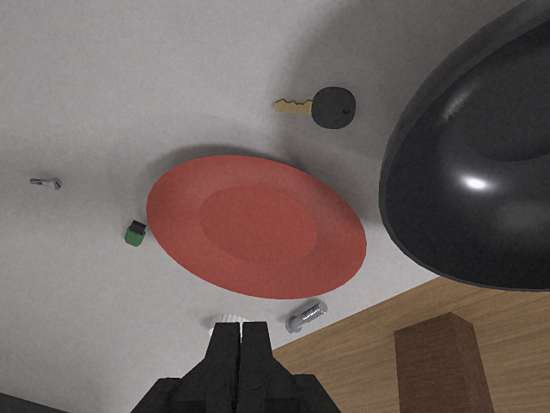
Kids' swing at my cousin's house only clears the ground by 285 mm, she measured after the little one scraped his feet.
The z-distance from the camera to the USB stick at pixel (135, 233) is 308 mm.
